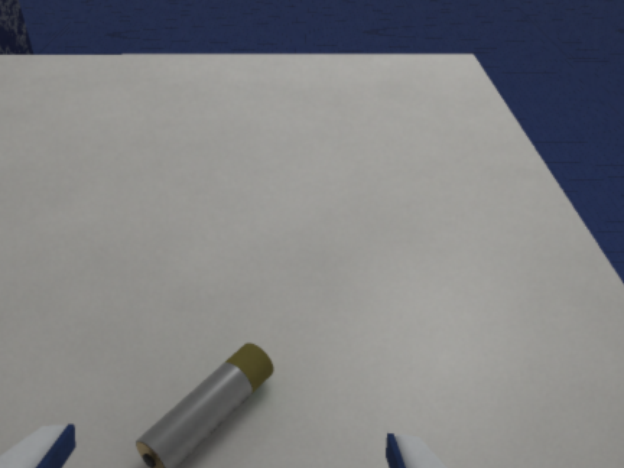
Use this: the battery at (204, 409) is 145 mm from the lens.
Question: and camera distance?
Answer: Based on your figure, 145 mm.

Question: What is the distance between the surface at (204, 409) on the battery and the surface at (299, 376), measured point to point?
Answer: Straight line: 33 mm.

